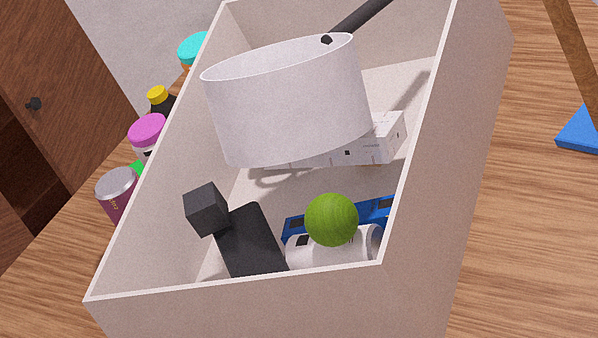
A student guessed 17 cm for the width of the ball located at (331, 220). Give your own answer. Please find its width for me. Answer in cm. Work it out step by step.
Distance from the camera ≈ 180.2 cm
Edges: (304, 220), (358, 220)
Apparent size = 358 − 304 = 54 px
Focal length ≈ 1490 px
Real size = distance from the camera × apparent size / focal length = 180.2 × 54 / 1490 = 6.5 cm
